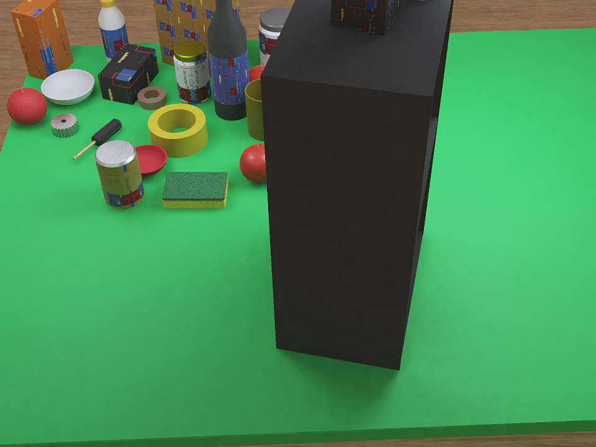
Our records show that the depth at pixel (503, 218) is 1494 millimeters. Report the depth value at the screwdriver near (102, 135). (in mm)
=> 1646
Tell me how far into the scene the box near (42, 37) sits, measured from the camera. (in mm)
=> 1739
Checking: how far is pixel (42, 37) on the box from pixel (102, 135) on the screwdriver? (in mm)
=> 278
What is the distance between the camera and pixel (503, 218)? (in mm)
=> 1494
